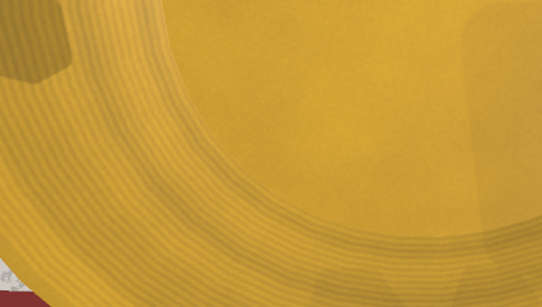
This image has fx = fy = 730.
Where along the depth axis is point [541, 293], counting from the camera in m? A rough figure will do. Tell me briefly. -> 0.16 metres or so.
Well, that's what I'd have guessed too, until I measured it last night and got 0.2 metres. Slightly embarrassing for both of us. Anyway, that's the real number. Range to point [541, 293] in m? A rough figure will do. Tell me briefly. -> Depth: 0.2 metres.
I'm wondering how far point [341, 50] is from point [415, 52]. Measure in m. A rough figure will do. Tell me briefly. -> 0.02 metres
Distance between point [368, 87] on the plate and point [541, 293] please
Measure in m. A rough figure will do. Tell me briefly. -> It comes to 0.08 metres.
